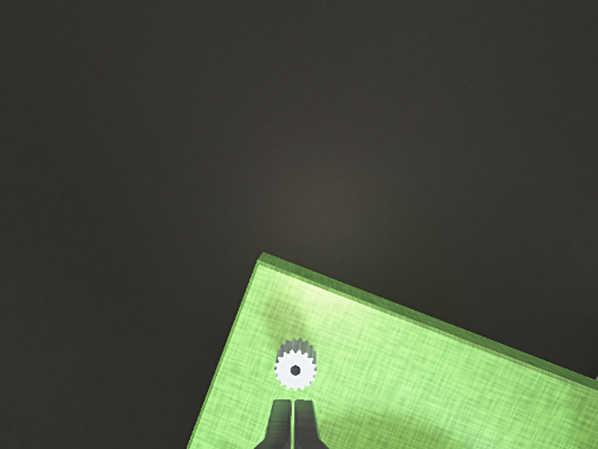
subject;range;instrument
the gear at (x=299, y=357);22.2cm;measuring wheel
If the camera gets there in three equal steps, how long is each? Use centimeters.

7.4 cm

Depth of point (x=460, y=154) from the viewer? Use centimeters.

about 101.1 cm

